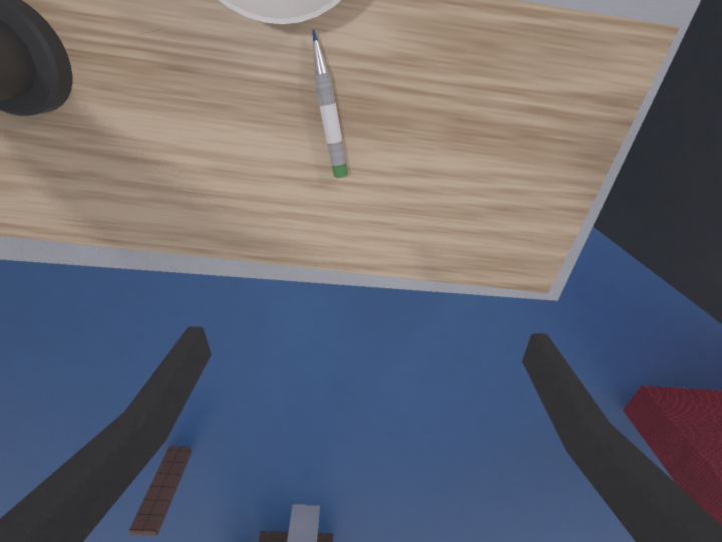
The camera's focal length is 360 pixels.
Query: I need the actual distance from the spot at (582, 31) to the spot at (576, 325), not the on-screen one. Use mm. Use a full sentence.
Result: In the real scene, the spot at (582, 31) and the spot at (576, 325) are separated by 1344 mm, point to point.
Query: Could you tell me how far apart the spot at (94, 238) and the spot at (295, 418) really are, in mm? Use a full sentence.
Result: The spot at (94, 238) and the spot at (295, 418) are 1483 mm apart.
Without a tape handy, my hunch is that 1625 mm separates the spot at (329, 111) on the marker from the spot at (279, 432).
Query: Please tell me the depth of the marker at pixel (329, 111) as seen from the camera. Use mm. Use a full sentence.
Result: The camera sees the marker at pixel (329, 111) at a depth of 313 mm.
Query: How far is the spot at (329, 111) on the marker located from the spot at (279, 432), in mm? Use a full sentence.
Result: The segment joining the spot at (329, 111) on the marker and the spot at (279, 432) has a length of 1741 mm.
